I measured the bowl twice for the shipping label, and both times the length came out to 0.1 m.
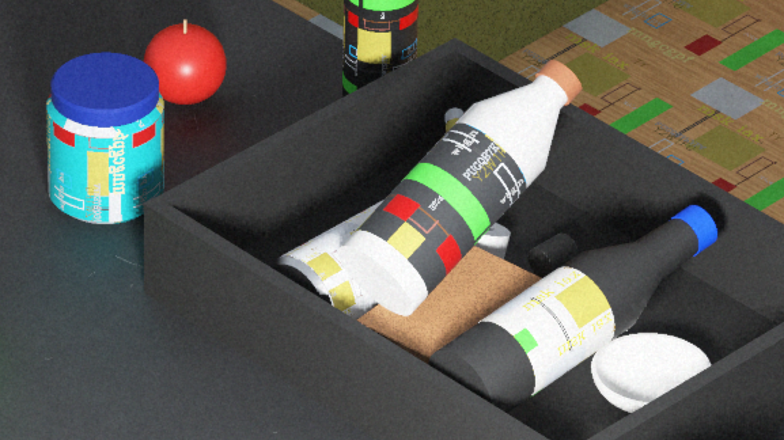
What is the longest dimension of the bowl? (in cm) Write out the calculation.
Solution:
Physical size = 10.0 cm, as given
There's nothing to calculate: the length is 10.0 cm.
